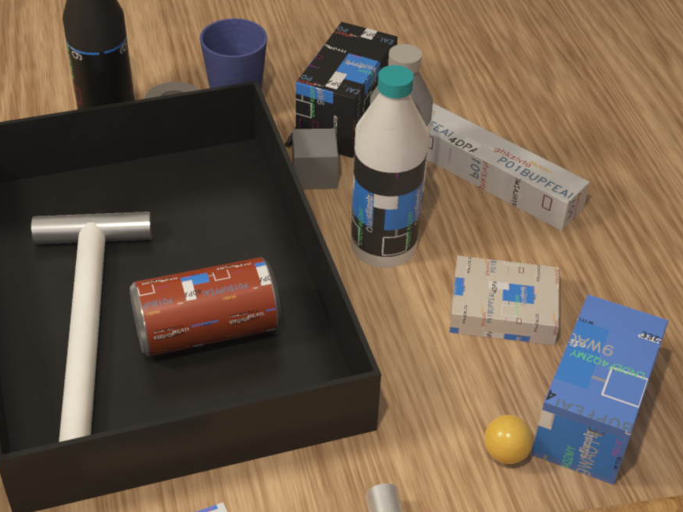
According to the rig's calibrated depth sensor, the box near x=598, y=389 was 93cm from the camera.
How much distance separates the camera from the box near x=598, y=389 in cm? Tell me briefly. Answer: 93cm.
